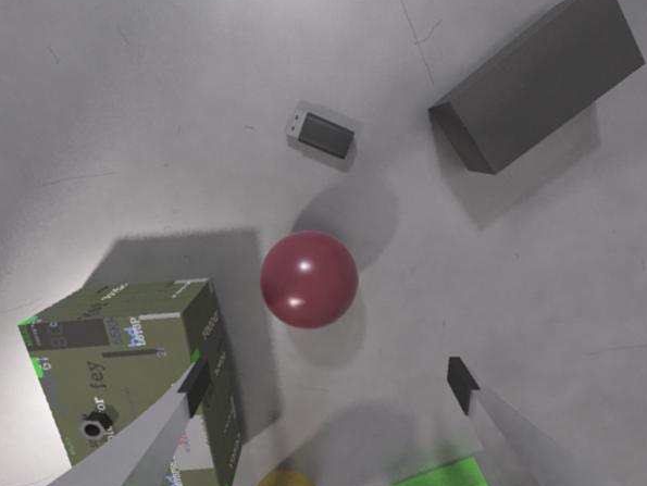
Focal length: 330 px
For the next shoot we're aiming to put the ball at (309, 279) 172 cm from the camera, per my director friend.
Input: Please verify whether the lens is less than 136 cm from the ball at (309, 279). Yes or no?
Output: yes
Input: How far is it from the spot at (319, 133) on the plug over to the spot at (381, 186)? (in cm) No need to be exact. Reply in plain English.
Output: The vector from the spot at (319, 133) on the plug to the spot at (381, 186) has a length of 5 cm.
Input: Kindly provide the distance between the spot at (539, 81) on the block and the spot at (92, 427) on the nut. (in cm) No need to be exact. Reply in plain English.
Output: Measured in 3D, the distance from the spot at (539, 81) on the block to the spot at (92, 427) on the nut is 30 cm.
